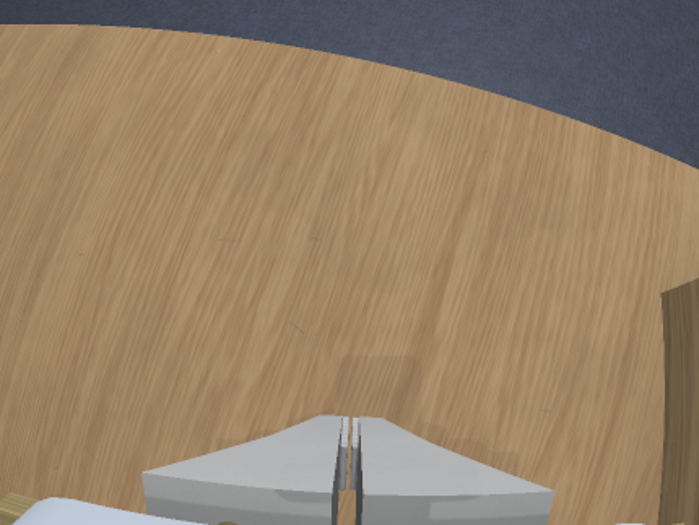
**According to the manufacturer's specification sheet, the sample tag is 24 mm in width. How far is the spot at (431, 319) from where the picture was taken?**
Roughly 212 mm.

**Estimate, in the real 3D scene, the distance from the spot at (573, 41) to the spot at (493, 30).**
Straight line: 210 mm.

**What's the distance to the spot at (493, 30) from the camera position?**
Approximately 1090 mm.

